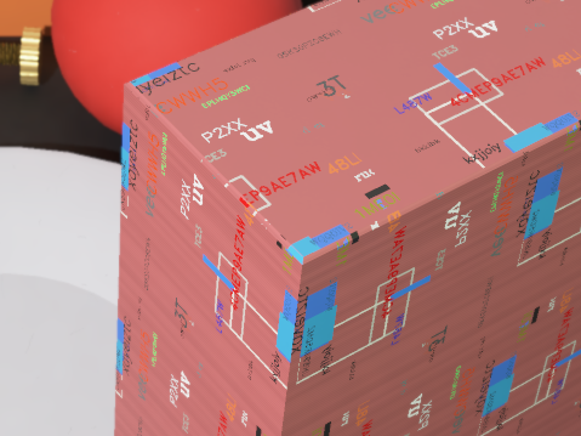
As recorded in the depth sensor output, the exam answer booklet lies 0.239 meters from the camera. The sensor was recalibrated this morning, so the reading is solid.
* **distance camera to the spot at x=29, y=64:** 0.682 meters
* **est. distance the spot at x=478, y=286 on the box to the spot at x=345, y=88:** 0.049 meters
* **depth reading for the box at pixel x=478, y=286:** 0.401 meters
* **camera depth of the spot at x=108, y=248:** 0.631 meters
